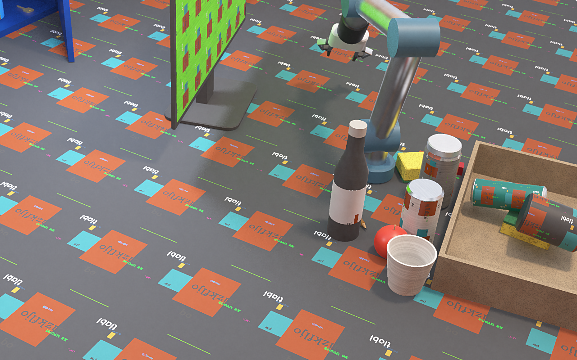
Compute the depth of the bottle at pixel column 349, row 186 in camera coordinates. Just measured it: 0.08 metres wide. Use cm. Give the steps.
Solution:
Real size = 8.0 cm, as given
Edge pixels: (333, 178), (367, 183)
Size in the image = √((367 − 333)² + (183 − 178)²) = 34 px
Focal length ≈ 790 px
Distance = focal length × real size / size in the image = 790 × 8.0 / 34 = 185.9 cm
